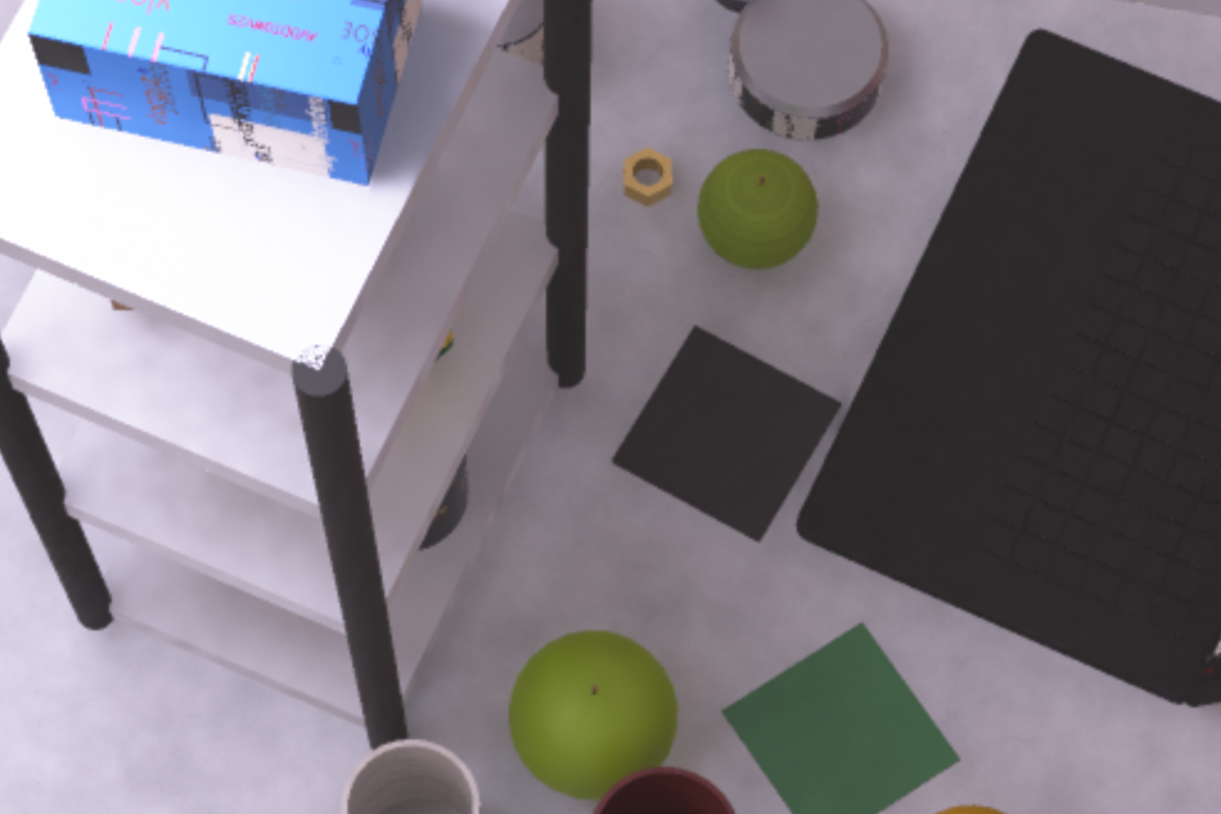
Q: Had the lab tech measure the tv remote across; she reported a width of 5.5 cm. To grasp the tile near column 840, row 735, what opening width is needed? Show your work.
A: Depth ≈ 158.4 cm
Edge pixels: (771, 781), (910, 689)
Apparent span = sqrt((910 - 771)^2 + (781 - 689)^2) = 167 px
Focal length ≈ 3130 px
Actual span = depth * apparent span / focal length = 158.4 * 167 / 3130 = 8.5 cm
